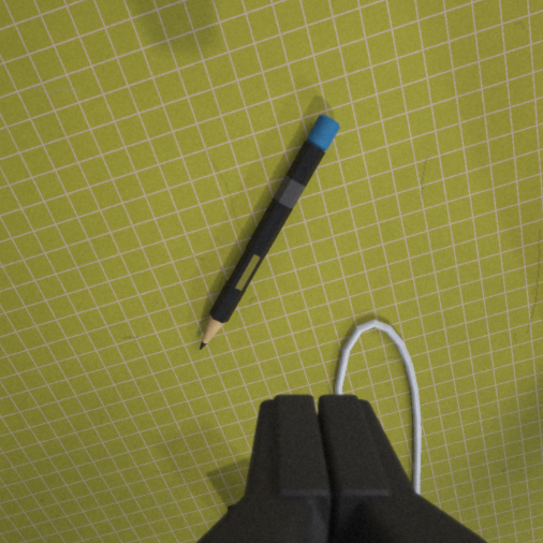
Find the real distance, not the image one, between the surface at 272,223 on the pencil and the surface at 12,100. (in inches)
approximately 4.6 in

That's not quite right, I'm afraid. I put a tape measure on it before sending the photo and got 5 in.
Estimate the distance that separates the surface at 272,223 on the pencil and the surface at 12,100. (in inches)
5 in

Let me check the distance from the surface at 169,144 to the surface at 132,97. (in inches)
approximately 1 in

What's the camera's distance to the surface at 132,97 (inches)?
approximately 6.7 in

